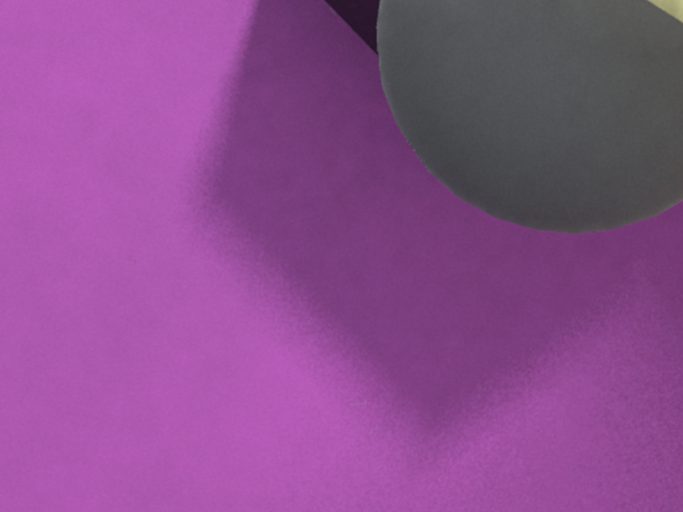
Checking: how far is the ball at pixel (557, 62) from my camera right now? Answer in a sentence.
The depth of the ball at pixel (557, 62) is 1128 millimetres.
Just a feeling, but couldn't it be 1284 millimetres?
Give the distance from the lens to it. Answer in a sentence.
Measured from the camera, the ball at pixel (557, 62) is 1128 millimetres away.
